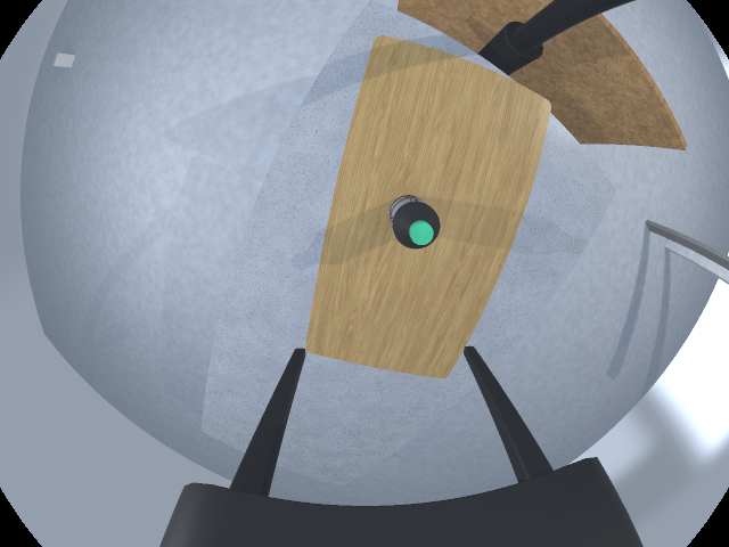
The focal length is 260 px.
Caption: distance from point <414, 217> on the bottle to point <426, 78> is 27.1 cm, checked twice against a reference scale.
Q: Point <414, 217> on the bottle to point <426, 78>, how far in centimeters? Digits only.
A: 27.1
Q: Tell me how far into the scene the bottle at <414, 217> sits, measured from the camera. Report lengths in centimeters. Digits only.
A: 34.3
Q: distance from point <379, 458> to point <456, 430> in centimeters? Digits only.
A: 145.6
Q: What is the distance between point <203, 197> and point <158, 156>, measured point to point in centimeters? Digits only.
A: 44.5
